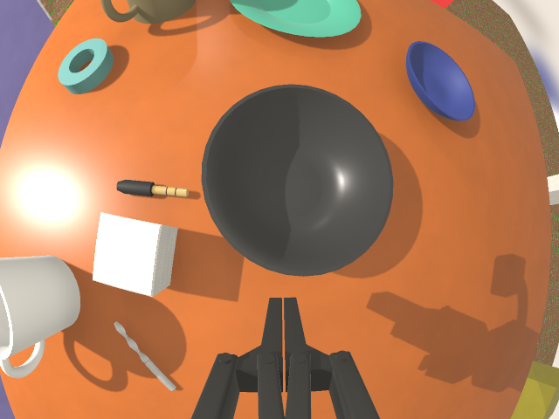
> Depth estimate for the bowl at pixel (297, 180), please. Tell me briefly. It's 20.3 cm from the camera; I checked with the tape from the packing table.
The depth of the bowl at pixel (297, 180) is 20.3 cm.
